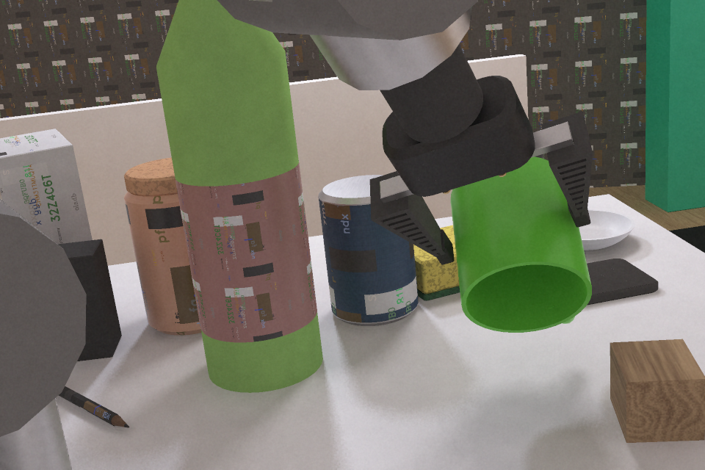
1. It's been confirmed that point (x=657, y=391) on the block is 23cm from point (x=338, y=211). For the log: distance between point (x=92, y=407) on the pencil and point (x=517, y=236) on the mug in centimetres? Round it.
26cm
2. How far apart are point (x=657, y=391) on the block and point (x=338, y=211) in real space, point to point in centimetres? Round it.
23cm
